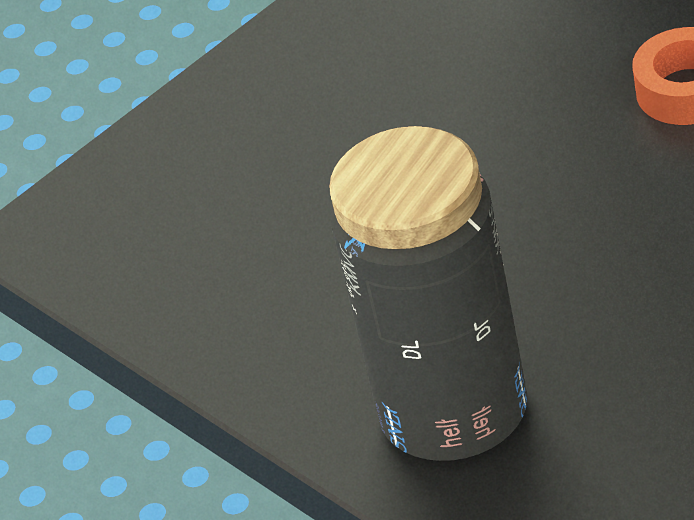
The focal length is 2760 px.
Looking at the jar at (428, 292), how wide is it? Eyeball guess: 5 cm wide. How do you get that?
Distance ≈ 118.2 cm
Edges: (351, 308), (506, 279)
Size in the image = √((506 − 351)² + (308 − 279)²) = 158 px
Real size = distance × size in the image ÷ focal length = 118.2 × 158 ÷ 2760 = 6.8 cm
